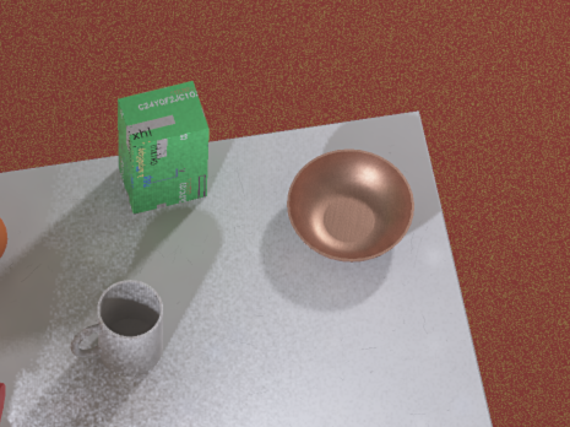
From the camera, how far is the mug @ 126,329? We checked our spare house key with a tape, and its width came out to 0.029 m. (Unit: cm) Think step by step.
Physical span ~ 8.8 cm
Edge pixels: (96, 313), (162, 341)
Apparent span = sqrt((162 - 96)**2 + (341 - 313)**2) = 72 px
Focal length ~ 3560 px
Depth = focal length * physical span / apparent span = 3560 * 8.8 / 72 = 435.1 cm
